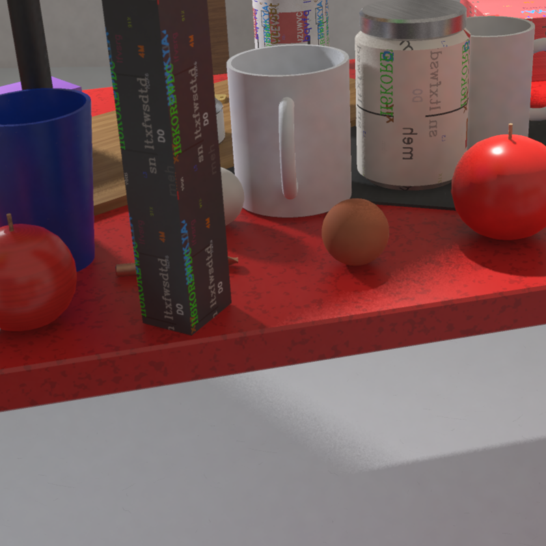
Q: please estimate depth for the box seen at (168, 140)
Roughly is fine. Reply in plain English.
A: Roughly 21 inches from the viewpoint.
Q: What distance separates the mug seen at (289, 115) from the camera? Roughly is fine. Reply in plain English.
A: Depth: 26 inches.
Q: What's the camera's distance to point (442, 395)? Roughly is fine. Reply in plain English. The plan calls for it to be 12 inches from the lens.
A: 68 inches from the camera.
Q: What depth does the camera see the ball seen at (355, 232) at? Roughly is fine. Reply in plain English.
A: About 24 inches from the camera.
